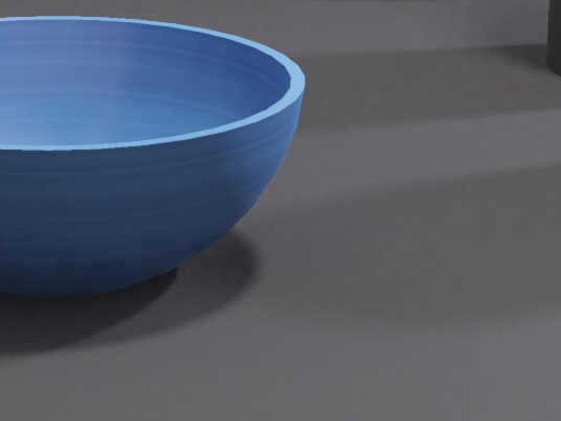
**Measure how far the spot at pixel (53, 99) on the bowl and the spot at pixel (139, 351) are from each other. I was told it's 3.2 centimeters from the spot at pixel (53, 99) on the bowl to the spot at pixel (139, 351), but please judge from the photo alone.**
About 10.6 centimeters.

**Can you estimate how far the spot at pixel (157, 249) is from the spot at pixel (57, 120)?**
I'd say 8.4 centimeters.

